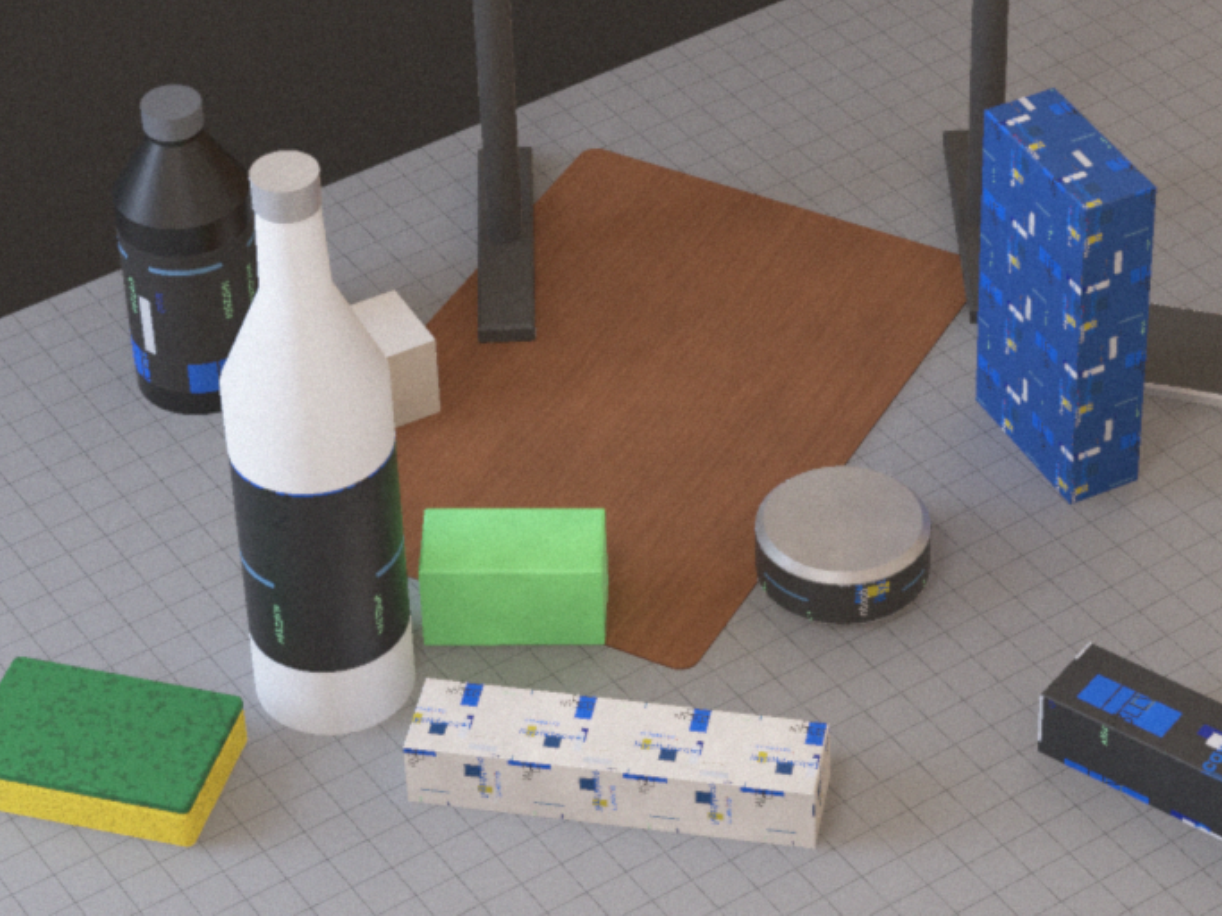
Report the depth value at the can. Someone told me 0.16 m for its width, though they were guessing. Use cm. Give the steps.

Actual size ≈ 8.3 cm
Edges: (755, 546), (929, 546)
Apparent size = 929 - 755 = 174 px
Focal length ≈ 4060 px
Depth = focal length * actual size / apparent size = 4060 * 8.3 / 174 = 193.7 cm
